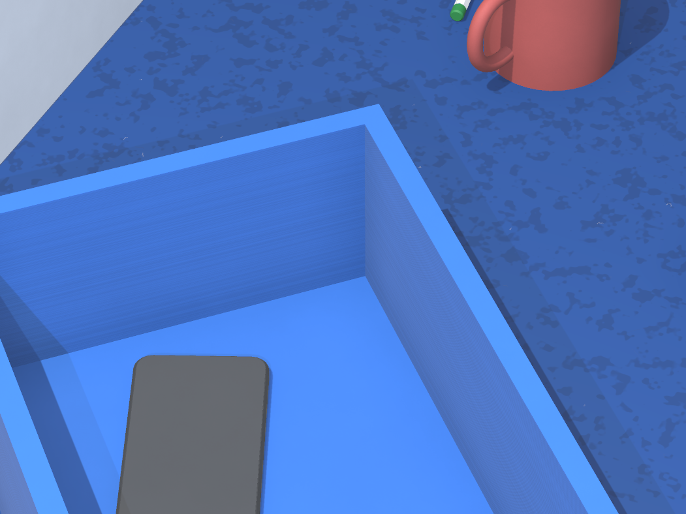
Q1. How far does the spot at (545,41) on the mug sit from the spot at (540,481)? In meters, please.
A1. Around 0.41 m

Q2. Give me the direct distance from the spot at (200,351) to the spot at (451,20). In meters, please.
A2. Around 0.34 m

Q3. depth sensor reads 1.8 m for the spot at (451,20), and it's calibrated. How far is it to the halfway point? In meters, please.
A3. 0.9 m

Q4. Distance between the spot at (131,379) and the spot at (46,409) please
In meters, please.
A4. Around 0.05 m

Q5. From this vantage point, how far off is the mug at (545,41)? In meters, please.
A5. Around 1.72 m

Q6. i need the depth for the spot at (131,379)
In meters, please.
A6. Around 1.56 m

